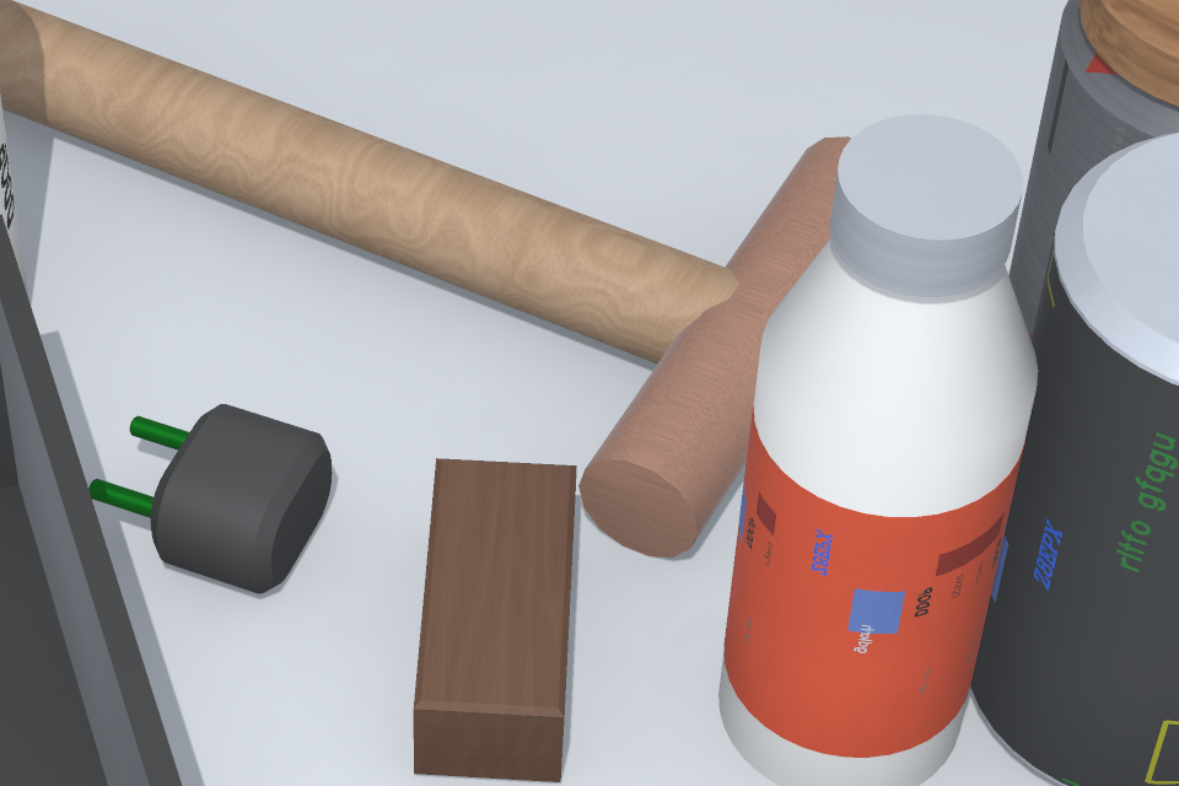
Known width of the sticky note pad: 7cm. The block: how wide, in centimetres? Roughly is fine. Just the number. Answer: 3
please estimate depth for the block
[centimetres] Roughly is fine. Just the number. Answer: 58
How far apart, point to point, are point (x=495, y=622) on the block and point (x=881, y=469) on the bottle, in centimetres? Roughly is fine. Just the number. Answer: 10
